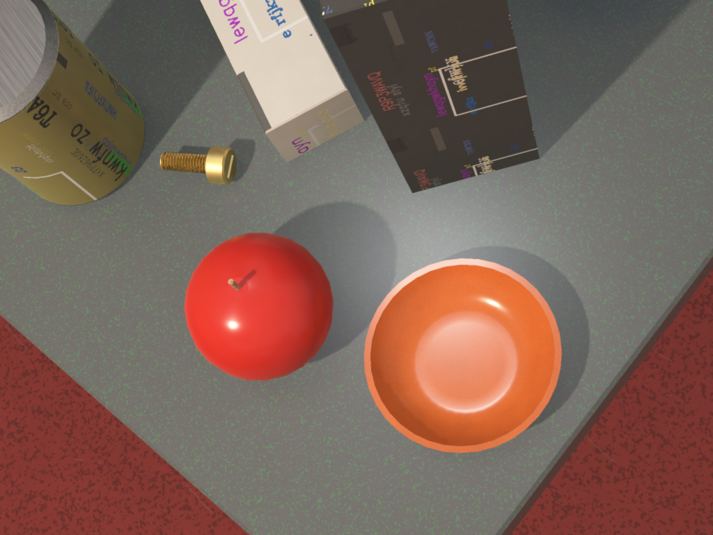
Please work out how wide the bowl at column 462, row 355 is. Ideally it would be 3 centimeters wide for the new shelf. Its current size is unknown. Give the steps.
Depth ≈ 54.2 cm
Edges: (393, 425), (532, 285)
Size in the image = √((532 - 393)² + (425 - 285)²) = 197 px
Focal length ≈ 1180 px
True size = depth × size in the image / focal length = 54.2 × 197 / 1180 = 9.0 cm
